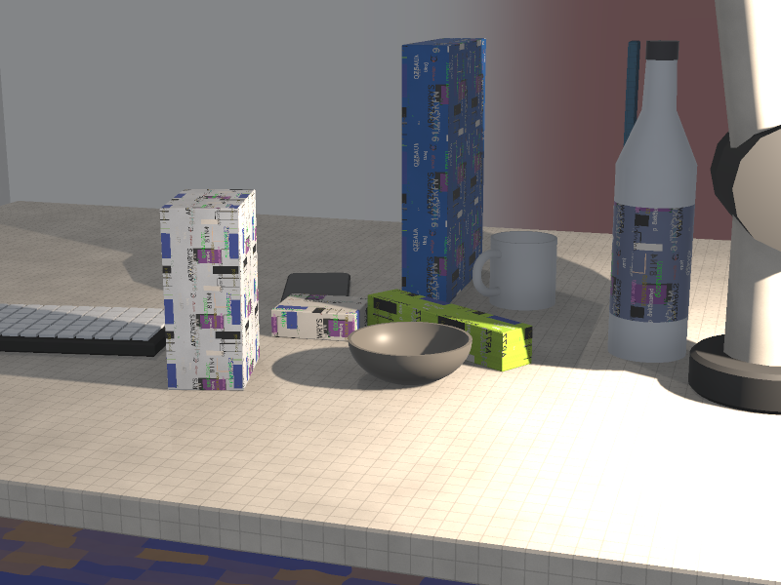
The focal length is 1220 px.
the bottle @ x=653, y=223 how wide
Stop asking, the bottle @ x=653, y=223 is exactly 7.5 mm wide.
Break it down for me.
7.5 mm can't be right, so I'll go by the picture.
Distance from the camera ≈ 115.5 cm
Opposite edges: (614, 199), (695, 203)
Apparent size = √((695 - 614)² + (203 - 199)²) = 81 px
True size = distance from the camera · apparent size / focal length = 115.5 · 81 / 1220 = 7.7 cm
